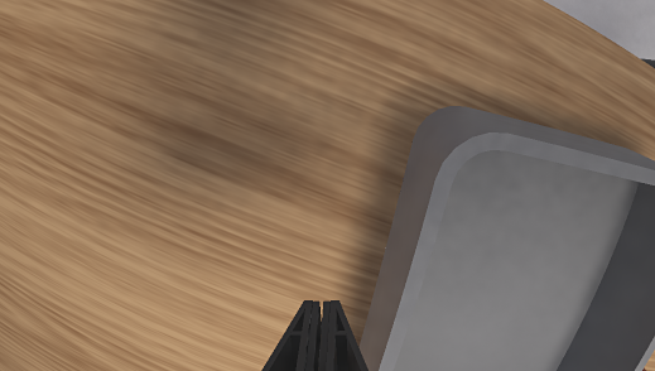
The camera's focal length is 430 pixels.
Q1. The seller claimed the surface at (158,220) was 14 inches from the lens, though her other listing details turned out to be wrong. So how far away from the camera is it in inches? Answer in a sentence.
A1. The depth of the surface at (158,220) is 11.4 inches.

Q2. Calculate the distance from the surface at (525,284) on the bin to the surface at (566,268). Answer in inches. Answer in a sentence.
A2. Measured in 3D, the distance from the surface at (525,284) on the bin to the surface at (566,268) is 1.3 inches.

